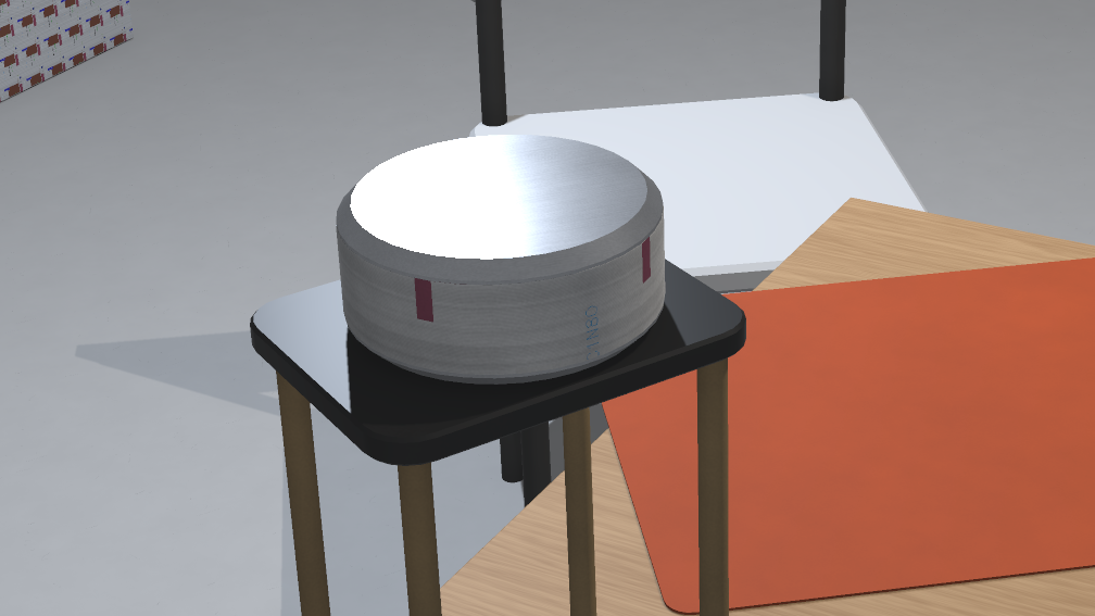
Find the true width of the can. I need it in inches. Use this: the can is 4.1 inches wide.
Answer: The physical width of the can comes out to 4.1 inches.
